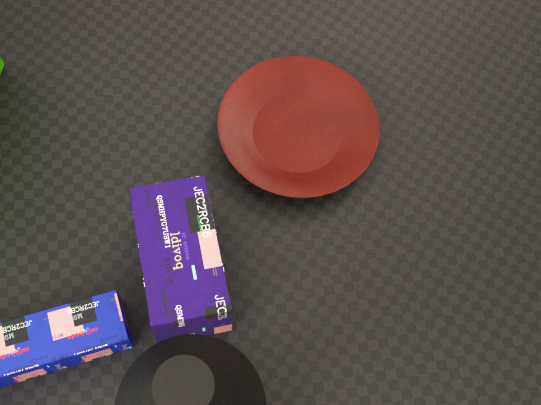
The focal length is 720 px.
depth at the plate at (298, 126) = 0.761 meters
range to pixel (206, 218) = 0.64 meters
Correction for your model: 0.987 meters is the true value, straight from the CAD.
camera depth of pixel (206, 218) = 0.987 meters
